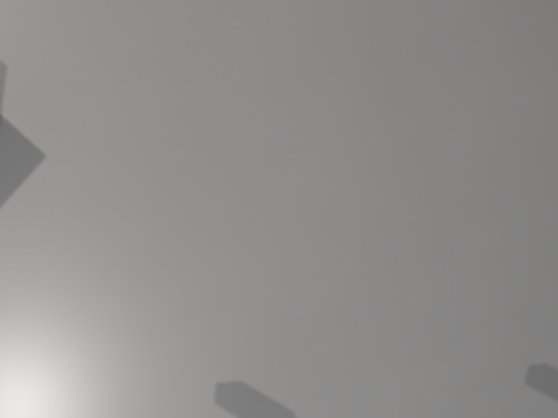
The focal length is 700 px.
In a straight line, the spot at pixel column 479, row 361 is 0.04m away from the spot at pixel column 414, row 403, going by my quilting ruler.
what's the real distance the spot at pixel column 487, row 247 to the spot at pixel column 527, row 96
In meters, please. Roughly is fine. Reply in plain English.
I get 0.08m.
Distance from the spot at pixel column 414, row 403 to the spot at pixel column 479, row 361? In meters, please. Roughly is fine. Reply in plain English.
It comes to 0.04m.
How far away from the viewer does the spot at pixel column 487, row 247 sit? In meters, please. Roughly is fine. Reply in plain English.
0.34m.
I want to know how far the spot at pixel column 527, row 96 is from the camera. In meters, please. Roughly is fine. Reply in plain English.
That's 0.33m.
